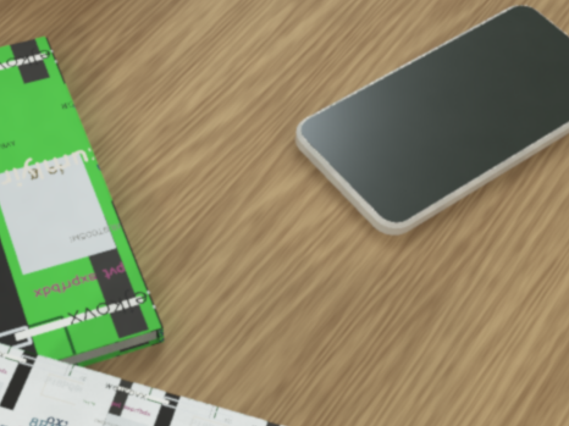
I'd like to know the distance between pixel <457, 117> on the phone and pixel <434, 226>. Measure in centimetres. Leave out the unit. 5.9
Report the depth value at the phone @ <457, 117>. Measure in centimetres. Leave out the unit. 48.1
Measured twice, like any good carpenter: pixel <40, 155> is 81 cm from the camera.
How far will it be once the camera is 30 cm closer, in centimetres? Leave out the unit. 51
